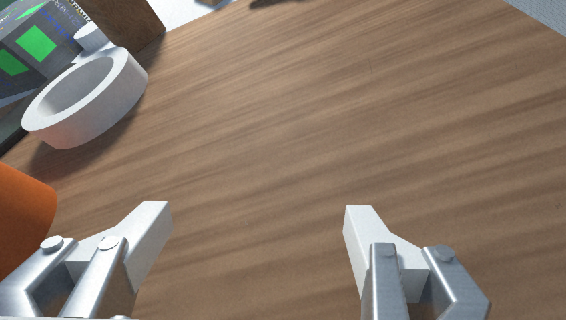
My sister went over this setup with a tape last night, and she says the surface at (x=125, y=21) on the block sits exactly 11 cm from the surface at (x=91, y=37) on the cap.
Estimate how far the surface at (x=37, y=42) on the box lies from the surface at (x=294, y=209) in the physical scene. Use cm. The direct distance between the surface at (x=37, y=42) on the box and the surface at (x=294, y=209) works out to 39.6 cm.
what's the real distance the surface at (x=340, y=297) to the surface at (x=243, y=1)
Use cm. Straight-line distance, the surface at (x=340, y=297) to the surface at (x=243, y=1): 28.8 cm.
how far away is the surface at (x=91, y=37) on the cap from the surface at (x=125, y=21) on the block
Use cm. Straight-line distance, the surface at (x=125, y=21) on the block to the surface at (x=91, y=37) on the cap: 11 cm.
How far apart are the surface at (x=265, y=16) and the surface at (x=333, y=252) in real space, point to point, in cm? Straight-line distance, the surface at (x=265, y=16) to the surface at (x=333, y=252): 21.6 cm.
